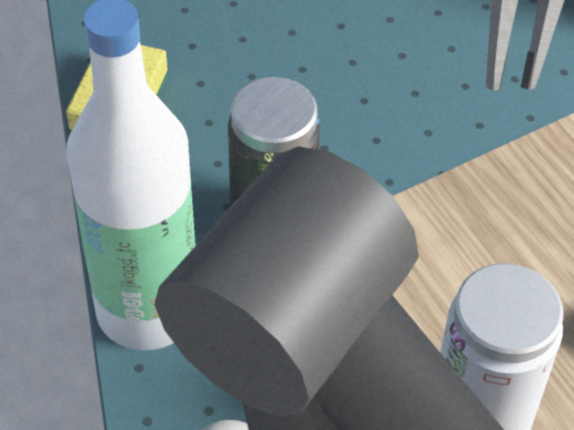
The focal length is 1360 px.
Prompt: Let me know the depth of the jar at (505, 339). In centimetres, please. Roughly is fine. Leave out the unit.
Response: 82

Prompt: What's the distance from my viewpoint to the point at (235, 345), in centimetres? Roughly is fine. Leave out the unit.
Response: 52

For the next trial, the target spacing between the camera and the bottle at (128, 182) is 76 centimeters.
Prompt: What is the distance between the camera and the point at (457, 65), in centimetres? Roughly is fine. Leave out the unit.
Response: 115

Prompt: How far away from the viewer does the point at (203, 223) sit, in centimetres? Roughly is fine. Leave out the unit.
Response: 105

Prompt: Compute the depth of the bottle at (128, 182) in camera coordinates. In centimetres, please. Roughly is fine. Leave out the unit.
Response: 83

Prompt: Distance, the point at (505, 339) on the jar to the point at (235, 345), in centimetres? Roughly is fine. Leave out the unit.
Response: 33

